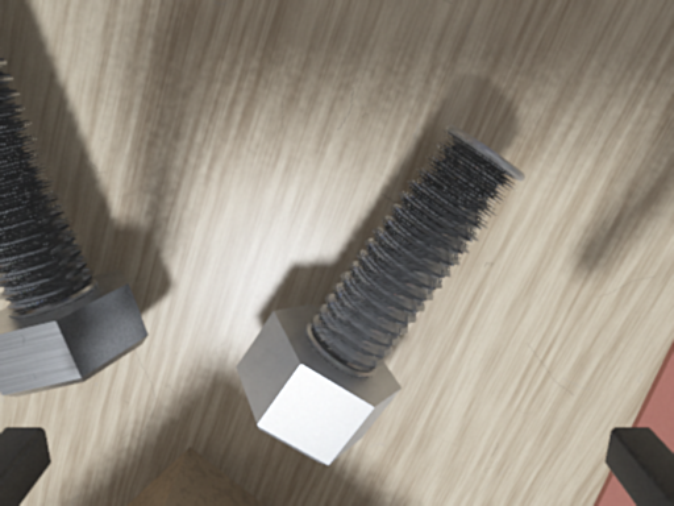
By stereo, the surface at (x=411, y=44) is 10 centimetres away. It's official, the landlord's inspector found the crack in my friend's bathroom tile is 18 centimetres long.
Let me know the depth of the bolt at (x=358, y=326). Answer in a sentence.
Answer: Along the camera's viewing axis, the bolt at (x=358, y=326) is 9.6 centimetres out.
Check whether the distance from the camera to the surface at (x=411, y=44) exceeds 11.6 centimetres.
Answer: No
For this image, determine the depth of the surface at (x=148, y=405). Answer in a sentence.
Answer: The depth of the surface at (x=148, y=405) is 12.5 centimetres.
